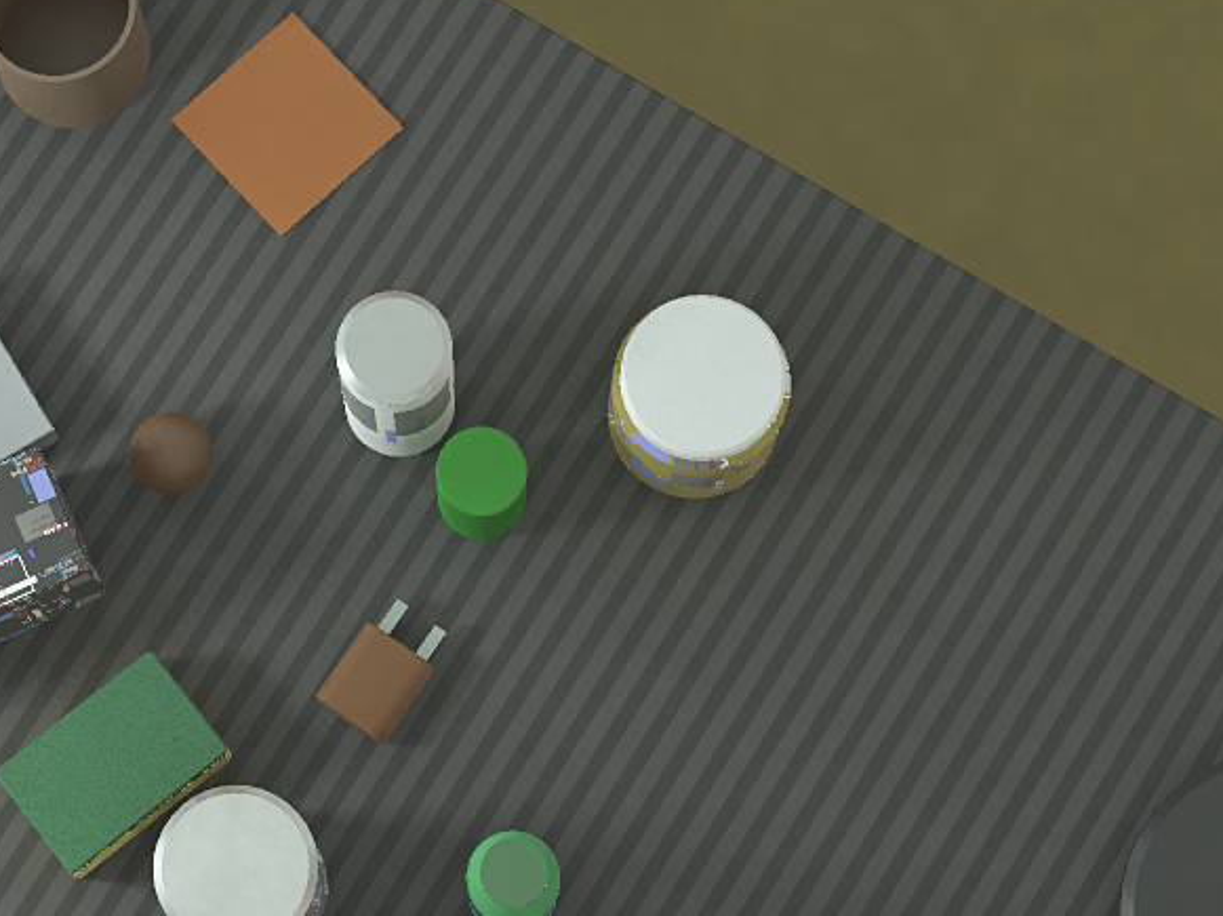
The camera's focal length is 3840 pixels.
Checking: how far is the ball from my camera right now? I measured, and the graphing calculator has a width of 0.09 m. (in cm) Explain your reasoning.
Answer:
Physical size ~ 3.8 cm
Opposite edges: (131, 453), (211, 453)
Size in pixels = 211 - 131 = 80 px
Depth = focal length * physical size / size in pixels = 3840 * 3.8 / 80 = 182.4 cm
